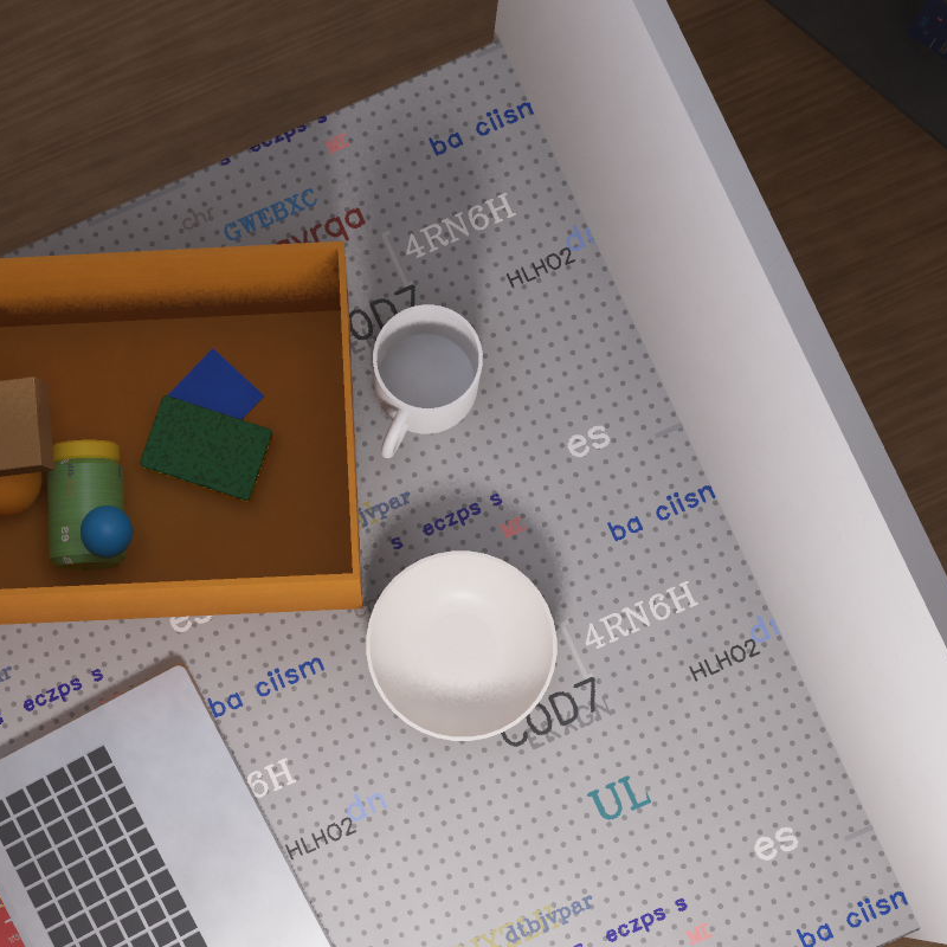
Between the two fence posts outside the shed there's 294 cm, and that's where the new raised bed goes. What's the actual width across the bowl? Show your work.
Distance from the camera ≈ 197.6 cm
Edges: (366, 646), (555, 646)
Apparent size = 555 - 366 = 189 px
Focal length ≈ 2410 px
Physical size = distance from the camera * apparent size / focal length = 197.6 * 189 / 2410 = 15.5 cm
